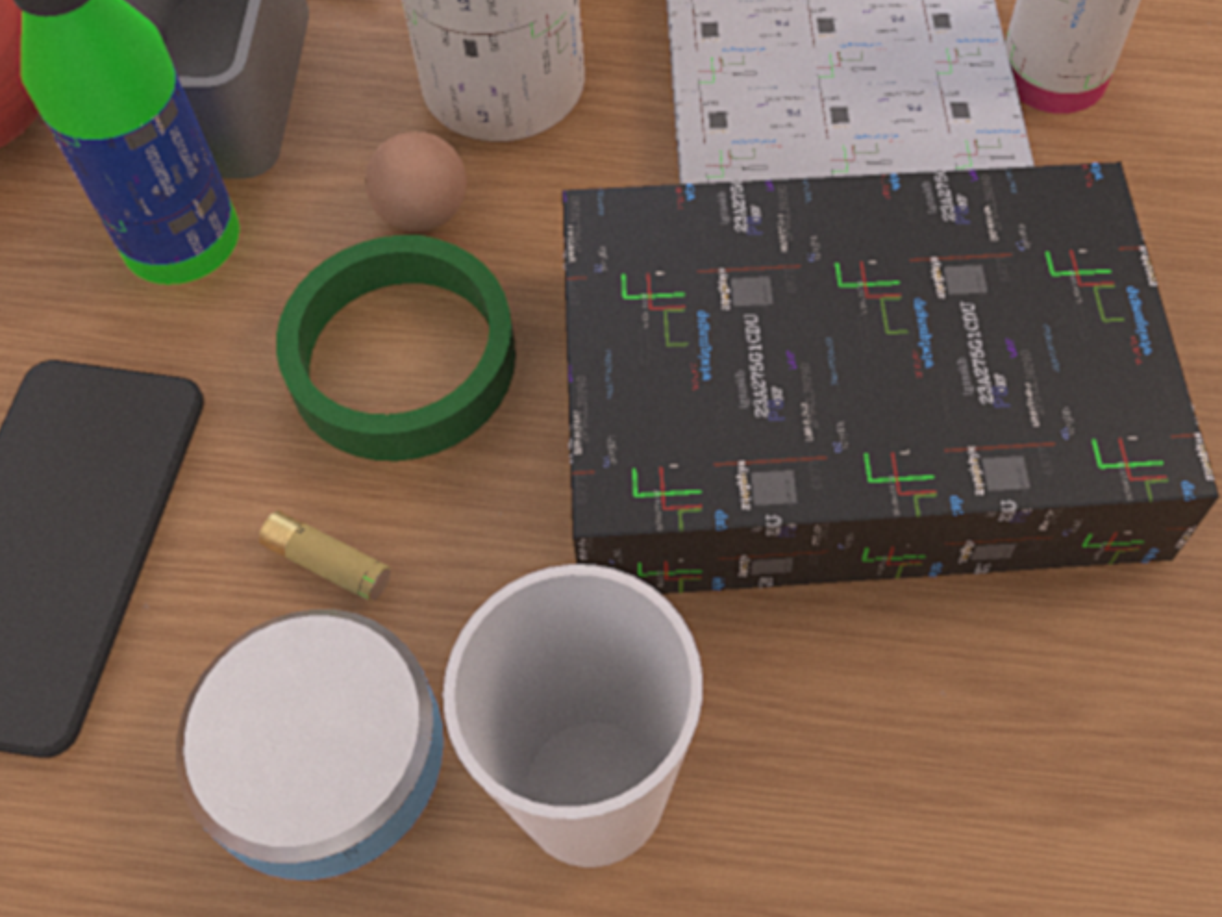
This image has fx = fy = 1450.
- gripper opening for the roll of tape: 3.6 inches
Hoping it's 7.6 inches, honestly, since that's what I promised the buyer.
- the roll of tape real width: 3.6 inches
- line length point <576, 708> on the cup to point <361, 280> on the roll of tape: 8.2 inches
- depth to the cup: 19.9 inches
